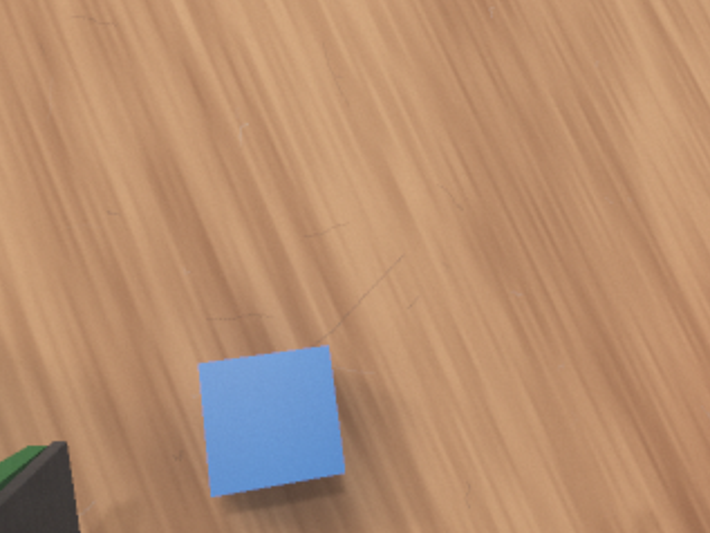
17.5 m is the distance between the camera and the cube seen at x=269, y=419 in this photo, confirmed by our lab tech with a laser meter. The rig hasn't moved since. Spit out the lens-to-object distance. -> I think there's been a mix-up: it looks like 17.5 cm, not 17.5 m.
